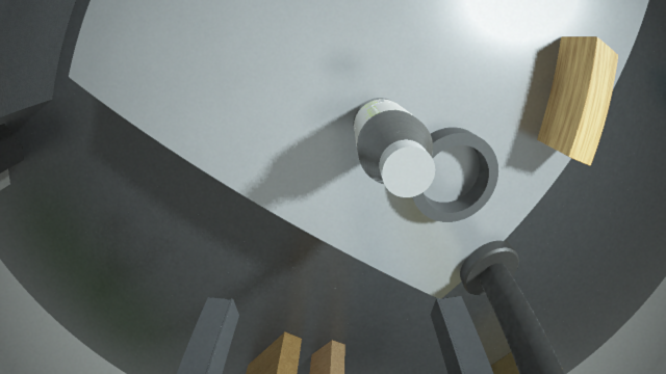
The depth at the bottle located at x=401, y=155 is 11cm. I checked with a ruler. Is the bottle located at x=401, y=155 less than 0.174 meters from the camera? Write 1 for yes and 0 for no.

1

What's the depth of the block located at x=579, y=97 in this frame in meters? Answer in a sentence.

The camera sees the block located at x=579, y=97 at a depth of 0.145 meters.

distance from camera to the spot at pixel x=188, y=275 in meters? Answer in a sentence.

Measured from the camera, the spot at pixel x=188, y=275 is 1 meter away.

